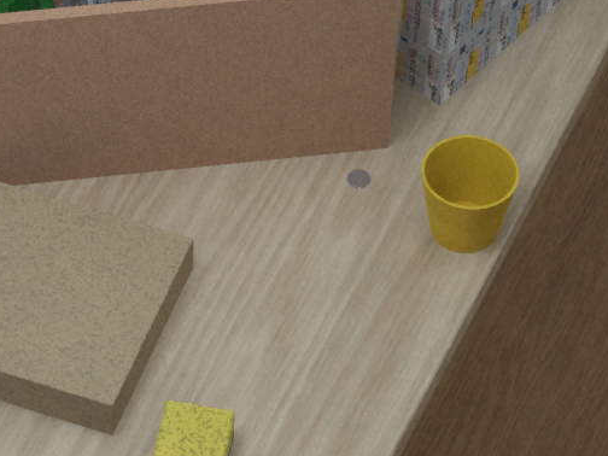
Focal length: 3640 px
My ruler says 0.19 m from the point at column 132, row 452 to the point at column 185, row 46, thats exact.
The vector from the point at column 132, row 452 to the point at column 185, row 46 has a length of 0.19 m.
